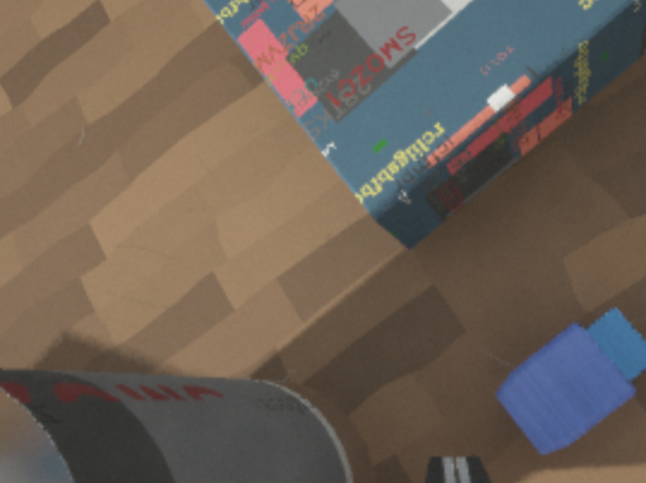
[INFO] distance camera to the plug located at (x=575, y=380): 119mm.
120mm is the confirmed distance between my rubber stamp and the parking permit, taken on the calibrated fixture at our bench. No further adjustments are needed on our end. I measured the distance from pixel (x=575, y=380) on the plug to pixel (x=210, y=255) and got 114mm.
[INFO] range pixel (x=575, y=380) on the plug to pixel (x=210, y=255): 114mm.
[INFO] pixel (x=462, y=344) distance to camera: 145mm.
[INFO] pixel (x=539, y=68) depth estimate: 124mm.
